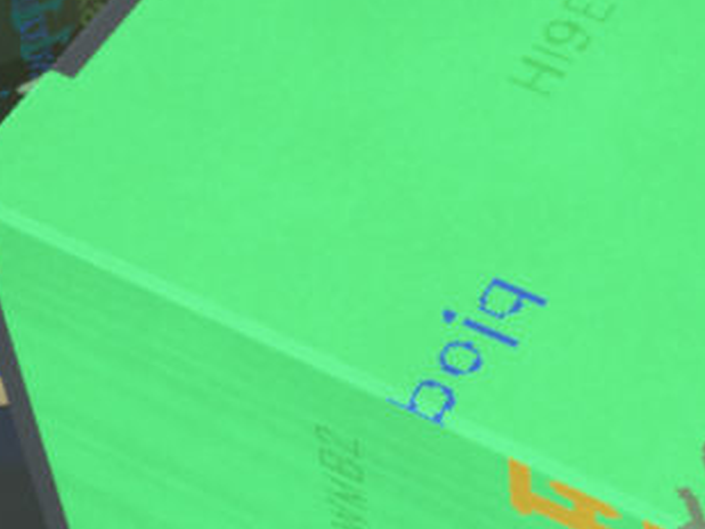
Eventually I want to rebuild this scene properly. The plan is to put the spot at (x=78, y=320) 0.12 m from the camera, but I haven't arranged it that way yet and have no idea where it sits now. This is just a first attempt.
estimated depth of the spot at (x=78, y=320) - 0.202 m
